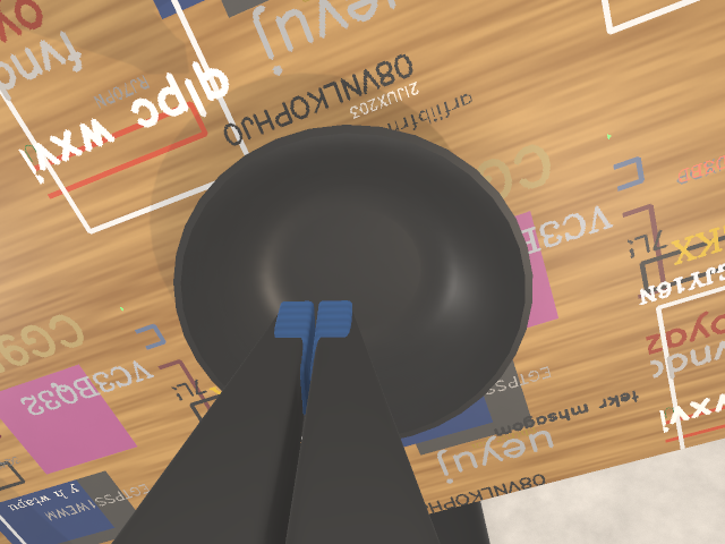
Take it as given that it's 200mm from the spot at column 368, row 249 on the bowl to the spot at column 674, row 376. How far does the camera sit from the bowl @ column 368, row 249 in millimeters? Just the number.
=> 288
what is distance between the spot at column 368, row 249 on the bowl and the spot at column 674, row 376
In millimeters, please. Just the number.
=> 200
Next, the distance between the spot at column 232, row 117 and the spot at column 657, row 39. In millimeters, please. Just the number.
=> 199
